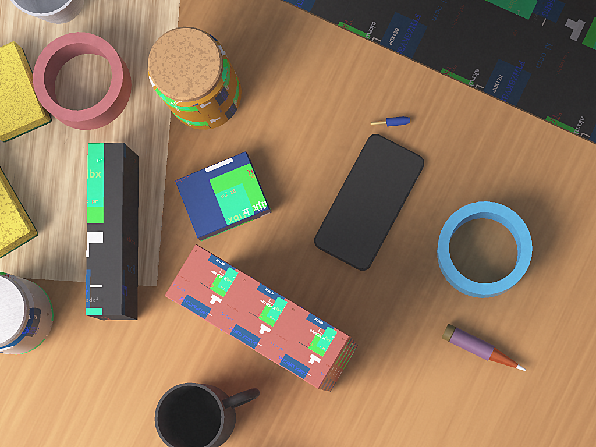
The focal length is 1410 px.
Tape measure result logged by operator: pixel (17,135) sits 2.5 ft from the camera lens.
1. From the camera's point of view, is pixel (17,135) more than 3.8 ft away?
no
